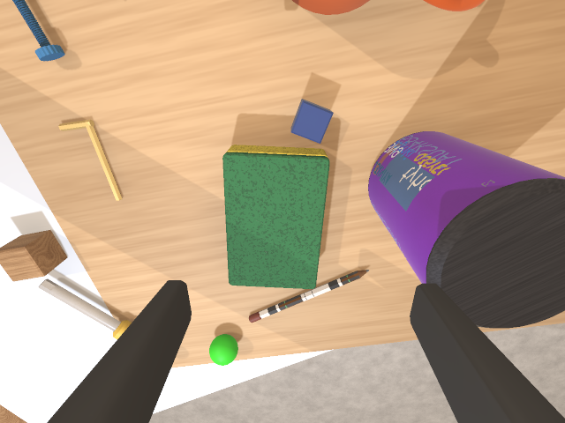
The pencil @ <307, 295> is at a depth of 25.7 centimeters.
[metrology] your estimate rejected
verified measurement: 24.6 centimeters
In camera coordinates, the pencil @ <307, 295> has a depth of 24.6 centimeters.
